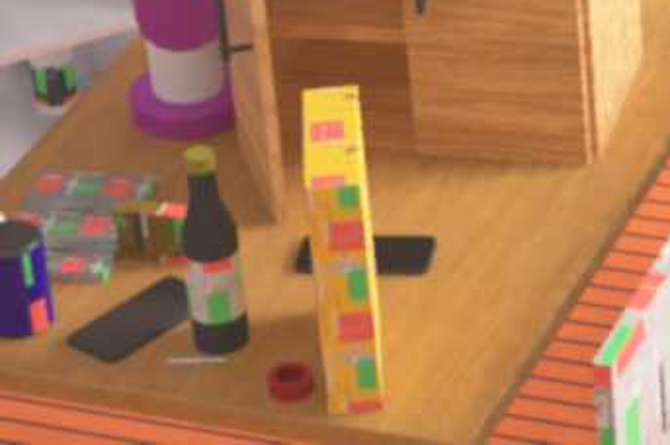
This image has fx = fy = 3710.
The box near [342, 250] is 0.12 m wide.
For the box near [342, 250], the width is 0.12 m.
